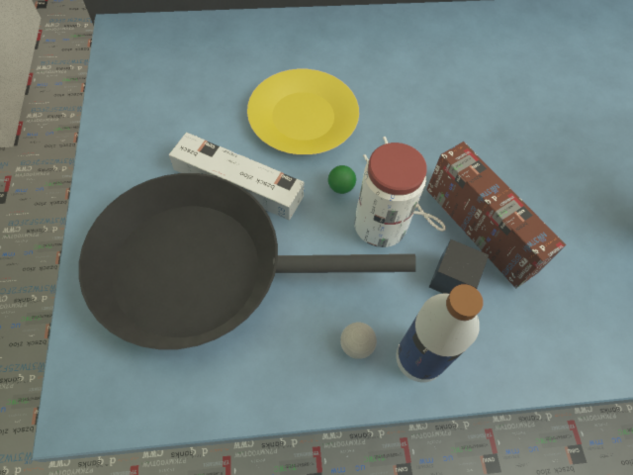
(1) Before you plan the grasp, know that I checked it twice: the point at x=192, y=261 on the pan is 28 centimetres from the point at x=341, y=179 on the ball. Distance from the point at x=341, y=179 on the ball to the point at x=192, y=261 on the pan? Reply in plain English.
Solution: Straight line: 28 centimetres.
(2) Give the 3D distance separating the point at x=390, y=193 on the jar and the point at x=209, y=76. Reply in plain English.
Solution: 51 centimetres
